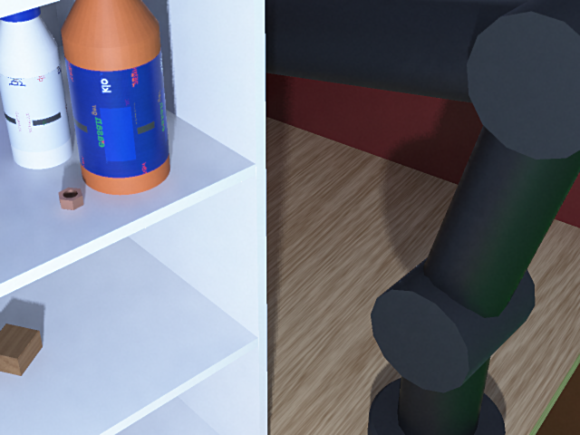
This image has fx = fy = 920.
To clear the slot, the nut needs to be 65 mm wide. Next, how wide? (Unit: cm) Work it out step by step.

Distance from the camera ≈ 65.7 cm
Opposite edges: (59, 201), (82, 196)
Apparent size = √((82 - 59)² + (201 - 196)²) = 24 px
Real size = distance from the camera × apparent size / focal length = 65.7 × 24 / 920 = 1.7 cm
